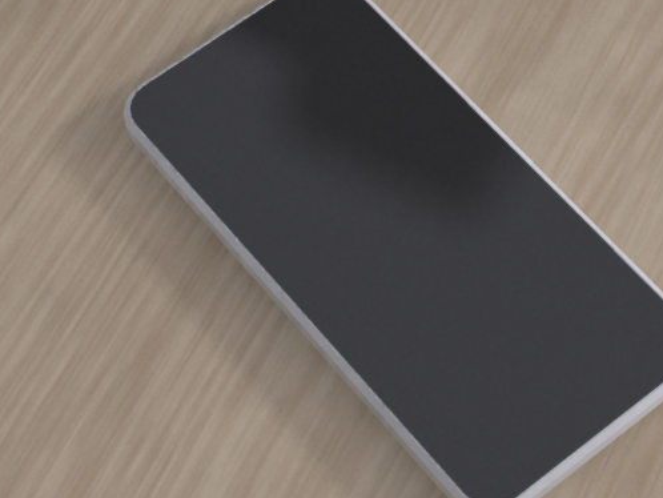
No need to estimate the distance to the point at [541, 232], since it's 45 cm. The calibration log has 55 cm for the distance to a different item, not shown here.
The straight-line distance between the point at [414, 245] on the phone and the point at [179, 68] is 8.3 cm.
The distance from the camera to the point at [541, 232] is 45 cm.
